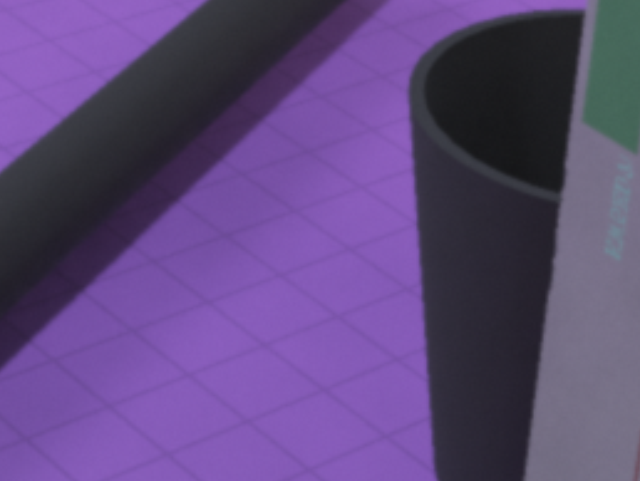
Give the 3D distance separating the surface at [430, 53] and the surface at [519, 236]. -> 54 mm
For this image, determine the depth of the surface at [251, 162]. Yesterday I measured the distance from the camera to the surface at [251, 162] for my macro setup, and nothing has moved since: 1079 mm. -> 1079 mm
